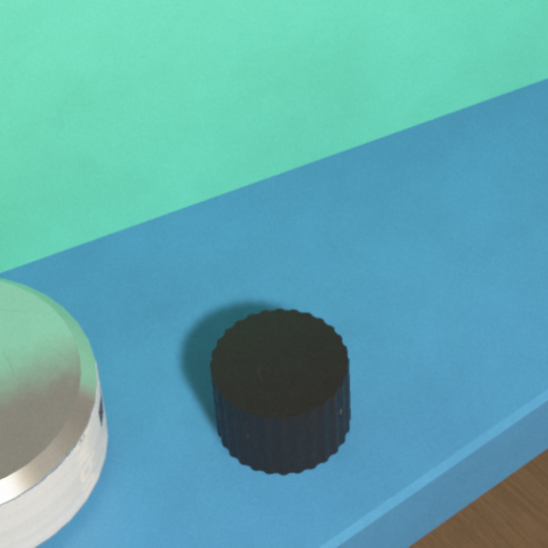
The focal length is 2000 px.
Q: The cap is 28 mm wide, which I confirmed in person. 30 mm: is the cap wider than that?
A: no
